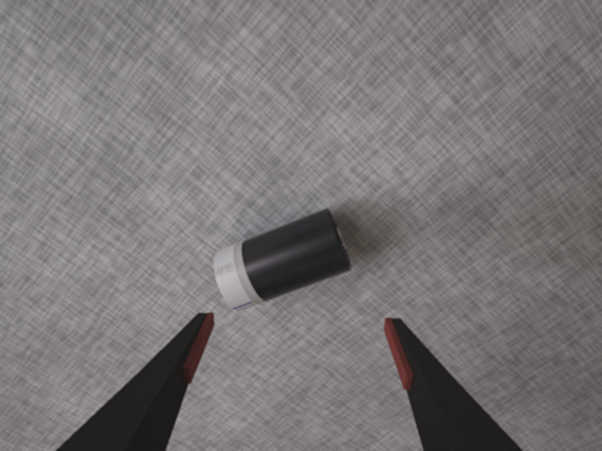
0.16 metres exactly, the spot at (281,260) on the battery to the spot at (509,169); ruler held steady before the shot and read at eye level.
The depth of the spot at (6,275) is 0.279 metres.
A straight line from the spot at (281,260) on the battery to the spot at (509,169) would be 0.16 metres long.
